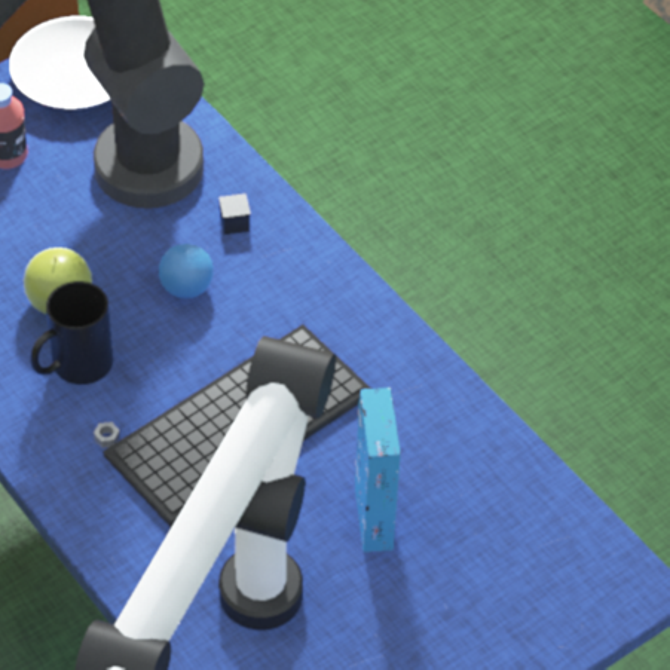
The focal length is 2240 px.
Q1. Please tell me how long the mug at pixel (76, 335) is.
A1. 0.12 metres

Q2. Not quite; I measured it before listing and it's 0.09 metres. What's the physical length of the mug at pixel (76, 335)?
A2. 0.09 metres

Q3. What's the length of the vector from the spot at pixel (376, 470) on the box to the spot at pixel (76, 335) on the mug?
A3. 0.31 metres

